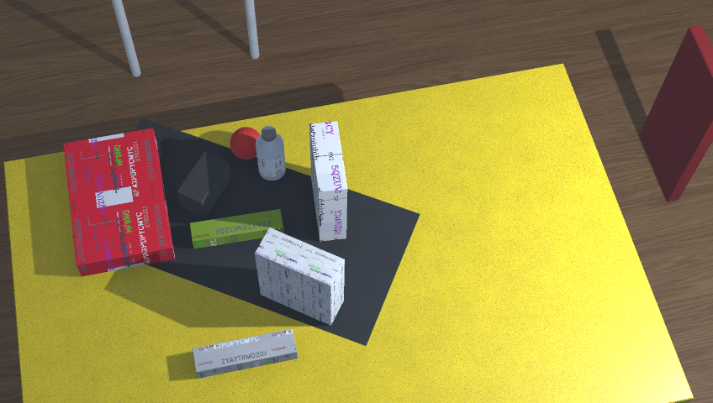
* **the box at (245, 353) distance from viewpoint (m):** 2.06
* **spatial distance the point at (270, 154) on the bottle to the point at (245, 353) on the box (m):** 0.41
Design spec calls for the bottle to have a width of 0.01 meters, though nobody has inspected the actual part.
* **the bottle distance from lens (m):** 2.19
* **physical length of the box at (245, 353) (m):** 0.19
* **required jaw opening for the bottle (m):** 0.06
